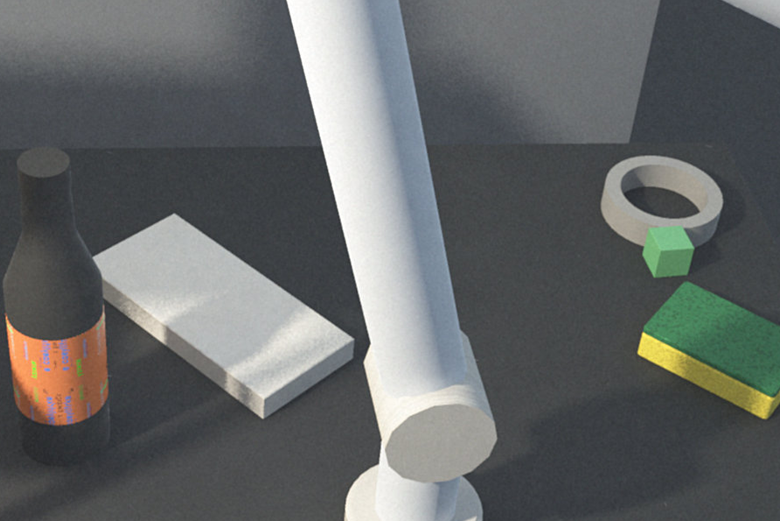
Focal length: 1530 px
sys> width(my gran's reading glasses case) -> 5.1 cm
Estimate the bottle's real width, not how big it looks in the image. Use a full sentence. The physical width of the bottle comes out to 5.8 cm.
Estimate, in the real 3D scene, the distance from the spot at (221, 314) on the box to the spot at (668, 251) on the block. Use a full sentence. Measured in 3D, the distance from the spot at (221, 314) on the box to the spot at (668, 251) on the block is 36.3 cm.
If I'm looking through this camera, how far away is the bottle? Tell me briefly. Measured from the camera, the bottle is 94.3 cm away.
